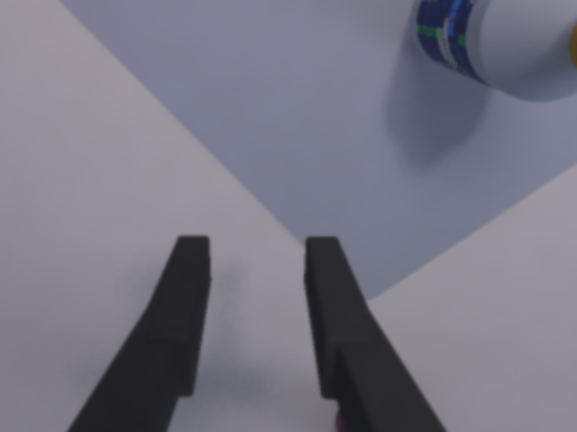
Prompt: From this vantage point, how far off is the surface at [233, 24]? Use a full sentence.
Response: The surface at [233, 24] has a depth from the camera of 30.7 cm.

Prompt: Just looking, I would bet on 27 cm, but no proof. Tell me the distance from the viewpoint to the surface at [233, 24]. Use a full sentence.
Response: The distance between the lens and the surface at [233, 24] is 30.7 cm.

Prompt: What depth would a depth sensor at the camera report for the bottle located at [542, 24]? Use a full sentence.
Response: The distance from the camera to the bottle located at [542, 24] is 19.1 cm.

